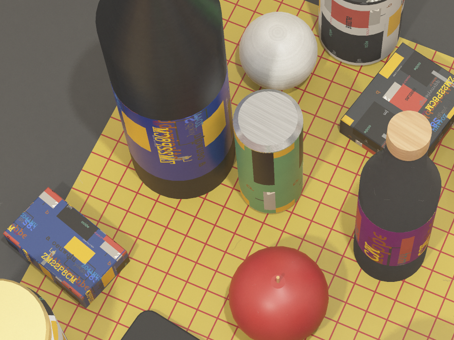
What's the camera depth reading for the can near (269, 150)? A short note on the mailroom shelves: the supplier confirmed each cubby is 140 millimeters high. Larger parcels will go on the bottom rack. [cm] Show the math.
Actual size ≈ 5.1 cm
Edge pixels: (236, 151), (302, 151)
Size in pixels = 302 − 236 = 66 px
Focal length ≈ 1420 px
Distance = focal length × actual size ÷ size in pixels = 1420 × 5.1 ÷ 66 = 109.7 cm
